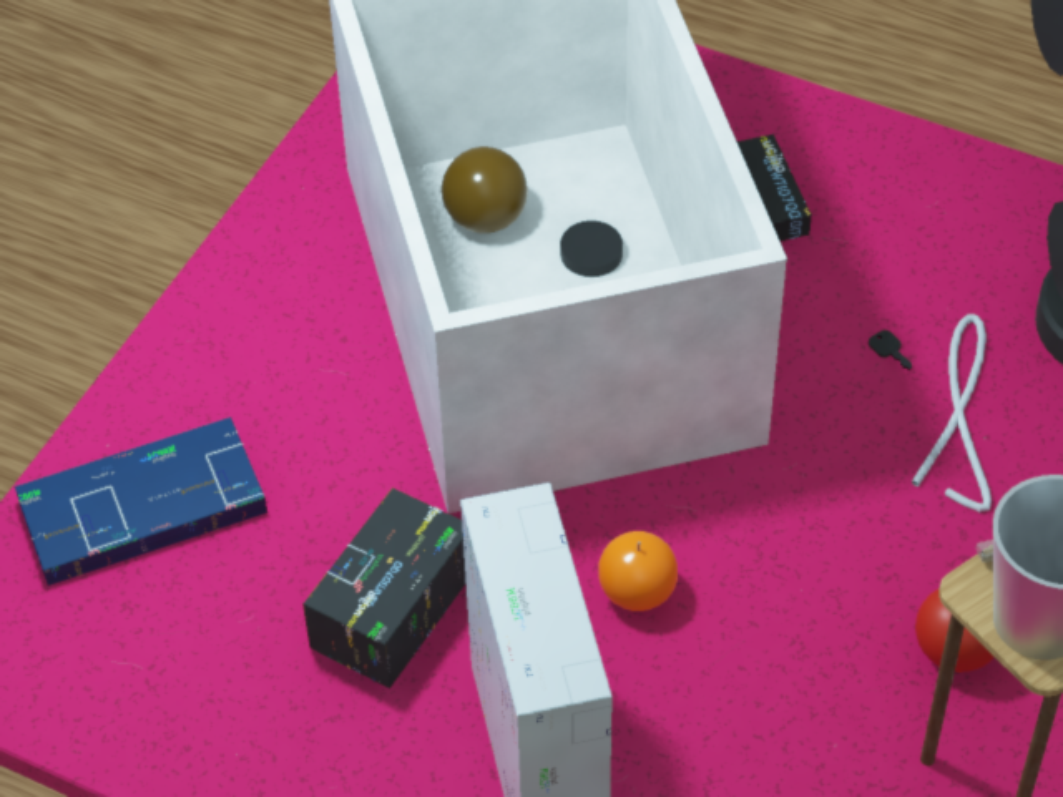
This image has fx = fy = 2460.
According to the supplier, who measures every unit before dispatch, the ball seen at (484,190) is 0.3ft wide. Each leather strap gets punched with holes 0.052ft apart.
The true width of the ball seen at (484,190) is 0.3ft.
